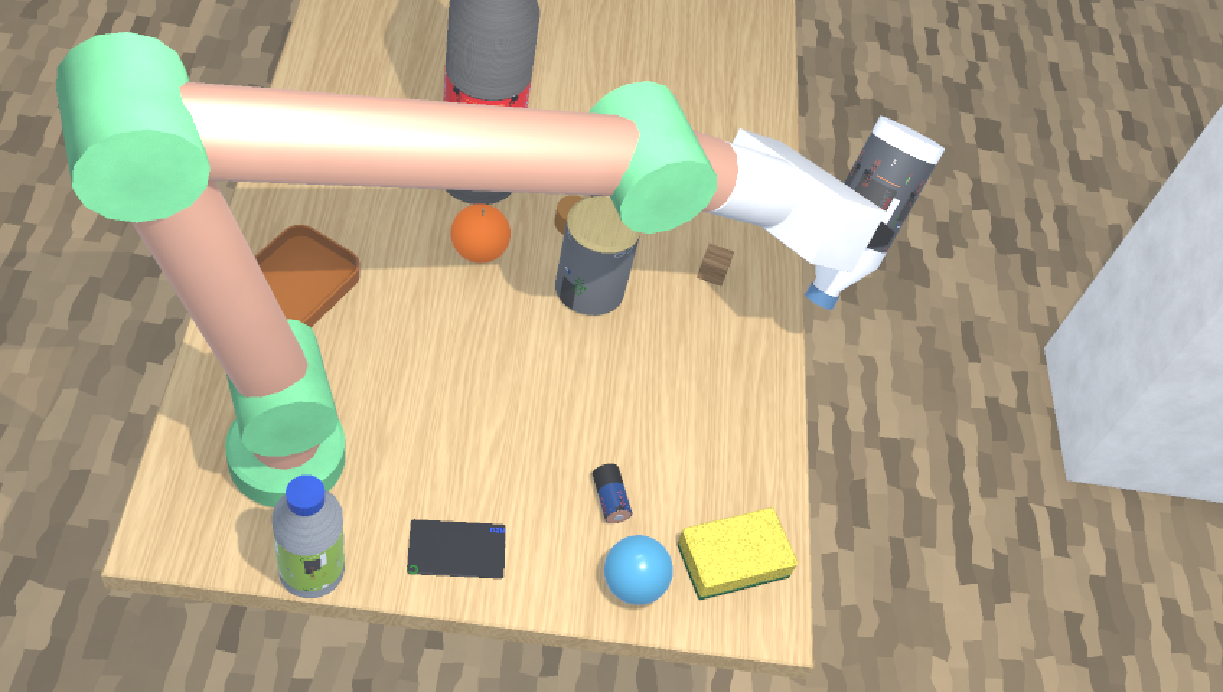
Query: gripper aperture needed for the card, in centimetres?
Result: It measures about 5 cm.
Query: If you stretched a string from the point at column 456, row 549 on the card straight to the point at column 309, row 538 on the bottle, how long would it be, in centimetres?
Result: My estimate is 16 cm.
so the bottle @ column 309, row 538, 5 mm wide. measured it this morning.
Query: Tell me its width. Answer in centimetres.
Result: Roughly 5 cm. The 5 mm figure must have the wrong number or unit.
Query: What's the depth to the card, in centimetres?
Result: 112 cm.
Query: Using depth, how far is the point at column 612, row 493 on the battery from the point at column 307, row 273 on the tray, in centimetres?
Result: The distance is about 39 cm.
